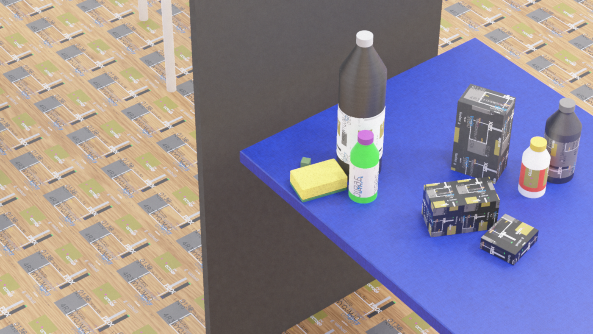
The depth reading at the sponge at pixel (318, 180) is 2.69 m.
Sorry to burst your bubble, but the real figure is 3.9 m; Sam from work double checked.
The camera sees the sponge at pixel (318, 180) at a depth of 3.9 m.
